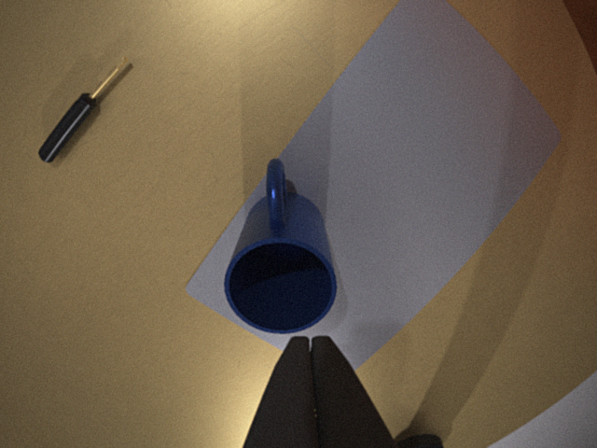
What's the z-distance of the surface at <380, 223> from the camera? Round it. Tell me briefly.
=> The distance between the lens and the surface at <380, 223> is 29 cm.
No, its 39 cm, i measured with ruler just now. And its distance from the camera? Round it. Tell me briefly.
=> The camera sees the surface at <380, 223> at a depth of 39 cm.
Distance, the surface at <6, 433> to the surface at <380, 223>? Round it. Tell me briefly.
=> From the surface at <6, 433> to the surface at <380, 223> it is 118 cm.
